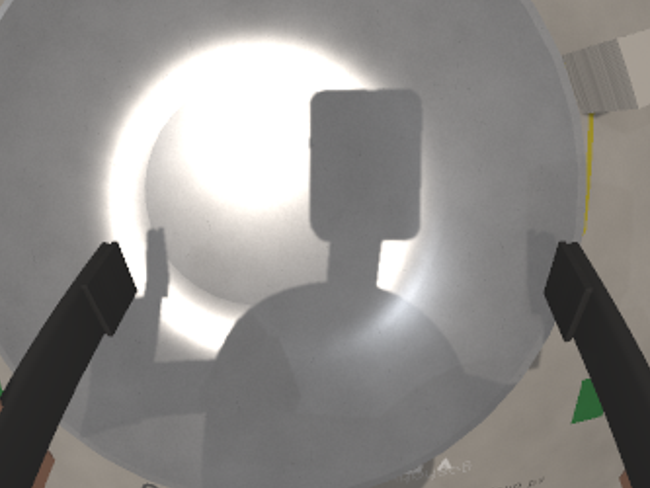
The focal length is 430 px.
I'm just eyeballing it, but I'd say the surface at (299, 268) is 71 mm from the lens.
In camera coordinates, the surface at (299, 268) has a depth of 137 mm.
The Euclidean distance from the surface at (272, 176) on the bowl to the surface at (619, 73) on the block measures 116 mm.
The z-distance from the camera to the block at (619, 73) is 103 mm.
